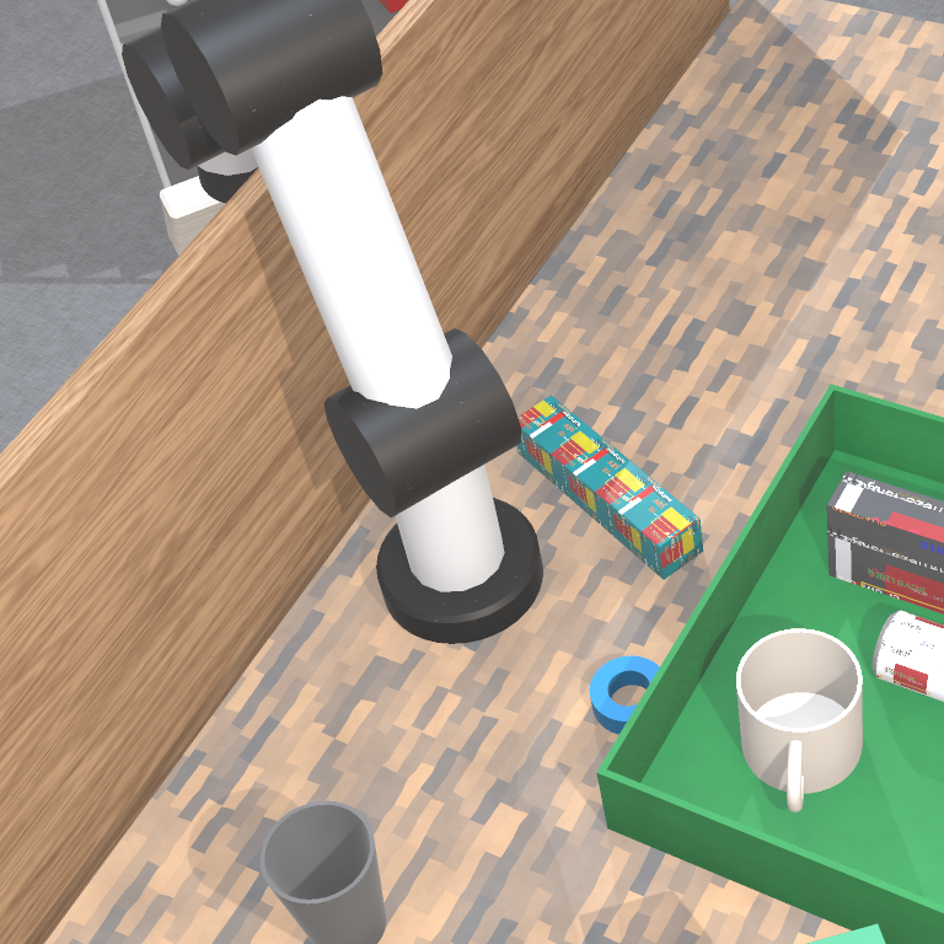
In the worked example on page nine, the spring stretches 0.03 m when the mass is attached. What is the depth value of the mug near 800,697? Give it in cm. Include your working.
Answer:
True size ≈ 8.5 cm
Edges: (739, 725), (862, 714)
Size in pixels = √((862 − 739)² + (725 − 714)²) = 123 px
Focal length ≈ 1910 px
Distance = focal length × true size / size in pixels = 1910 × 8.5 / 123 = 132.0 cm
